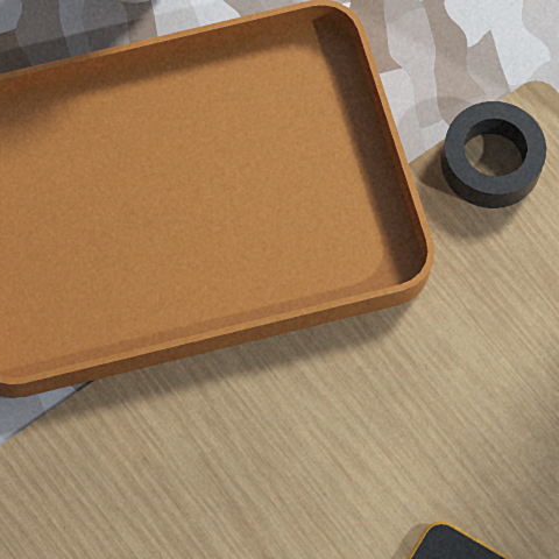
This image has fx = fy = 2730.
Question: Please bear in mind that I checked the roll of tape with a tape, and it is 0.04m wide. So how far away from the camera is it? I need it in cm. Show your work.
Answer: True size = 4.0 cm (from the question)
Endpoints: (445, 139), (540, 170)
Size in pixels = √((540 - 445)² + (170 - 139)²) = 100 px
Depth = focal length × true size / size in pixels = 2730 × 4.0 / 100 = 109.2 cm
